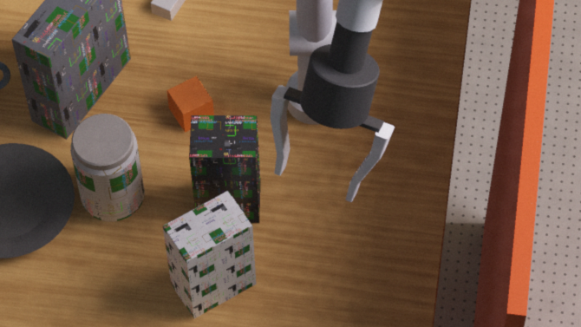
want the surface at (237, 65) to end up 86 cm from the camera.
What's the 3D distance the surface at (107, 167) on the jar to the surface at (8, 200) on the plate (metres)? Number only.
0.2
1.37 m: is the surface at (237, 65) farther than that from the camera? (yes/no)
Yes
